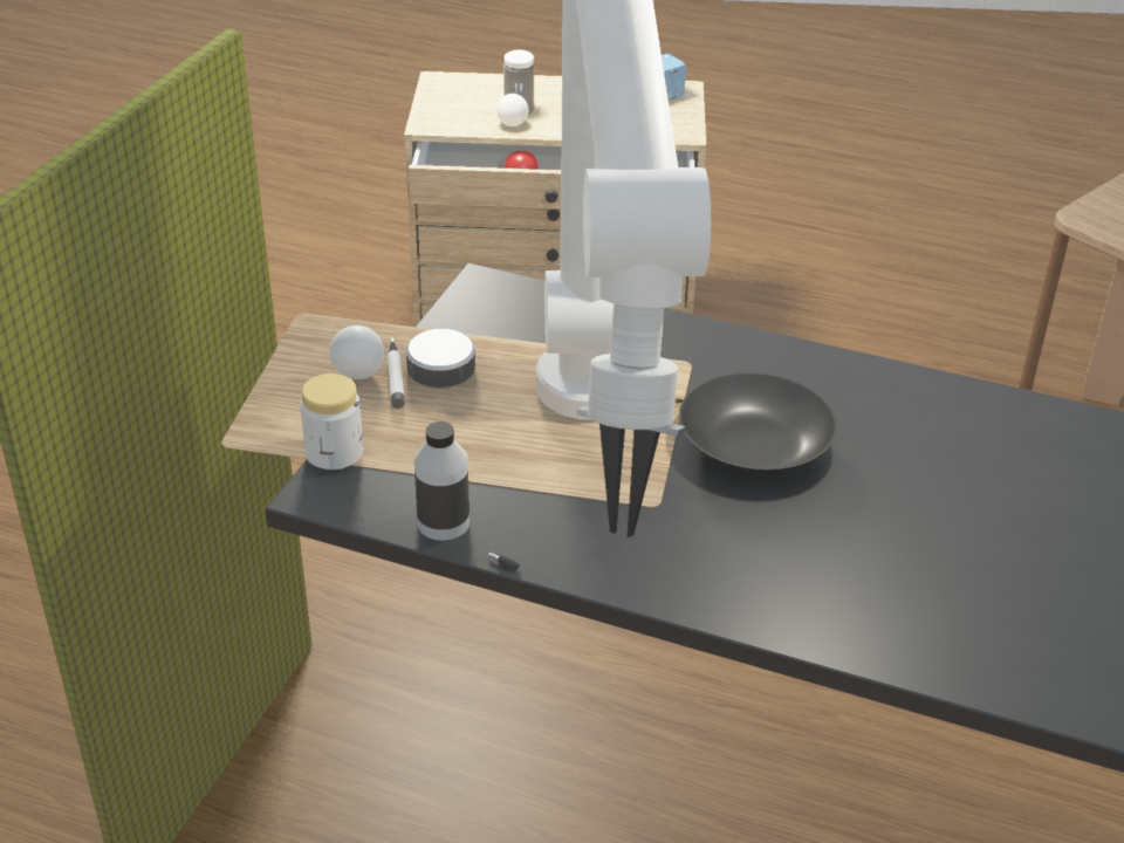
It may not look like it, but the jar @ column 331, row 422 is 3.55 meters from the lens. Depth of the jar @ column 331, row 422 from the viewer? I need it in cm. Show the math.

Depth ≈ 355.0 cm, as given
Answer: 355.0 cm
